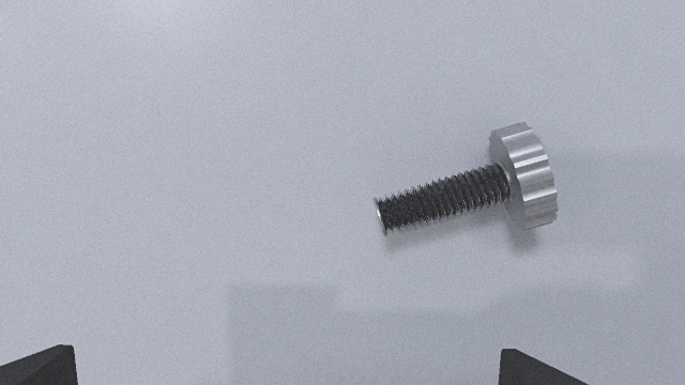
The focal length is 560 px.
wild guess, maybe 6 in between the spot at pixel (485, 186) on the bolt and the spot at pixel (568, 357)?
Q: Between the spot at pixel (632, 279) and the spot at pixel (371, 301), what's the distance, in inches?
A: 3.2 in
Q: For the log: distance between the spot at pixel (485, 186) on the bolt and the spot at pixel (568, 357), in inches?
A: 2.8 in
